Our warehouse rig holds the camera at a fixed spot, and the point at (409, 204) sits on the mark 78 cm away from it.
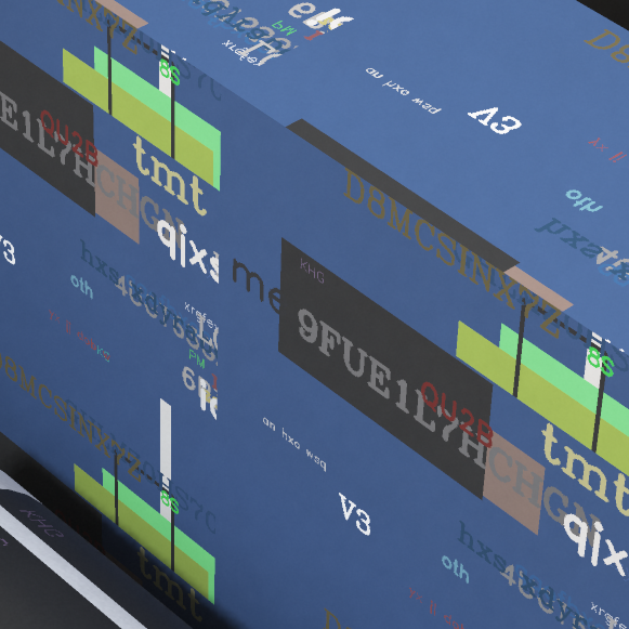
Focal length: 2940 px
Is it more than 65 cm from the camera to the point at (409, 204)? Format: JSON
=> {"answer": true}
